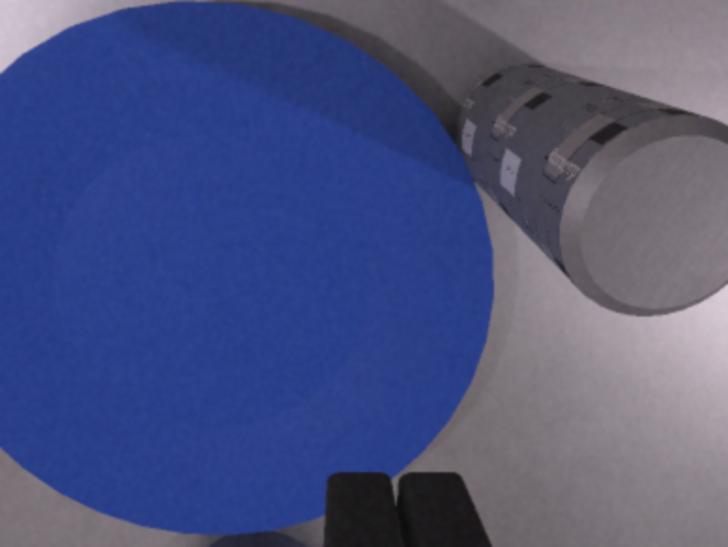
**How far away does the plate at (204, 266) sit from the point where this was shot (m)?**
Approximately 0.321 meters.

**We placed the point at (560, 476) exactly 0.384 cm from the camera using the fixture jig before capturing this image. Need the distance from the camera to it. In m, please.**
Roughly 0.384 meters. The 0.384 cm figure must have the wrong number or unit.

